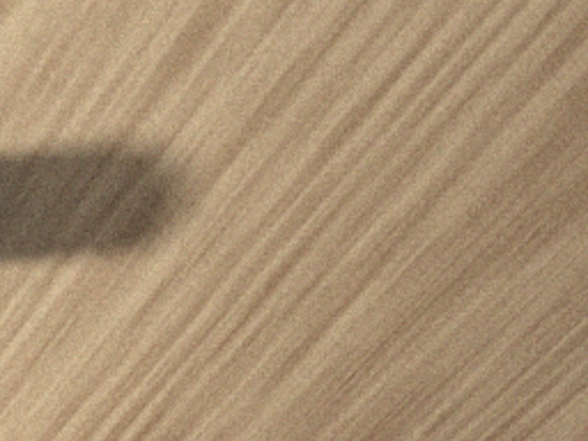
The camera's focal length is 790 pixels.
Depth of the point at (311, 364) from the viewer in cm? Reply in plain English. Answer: Approximately 35 cm.
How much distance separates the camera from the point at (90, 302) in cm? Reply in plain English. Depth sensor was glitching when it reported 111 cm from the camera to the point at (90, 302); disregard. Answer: 30 cm, roughly.
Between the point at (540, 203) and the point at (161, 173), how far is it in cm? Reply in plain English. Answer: roughly 15 cm
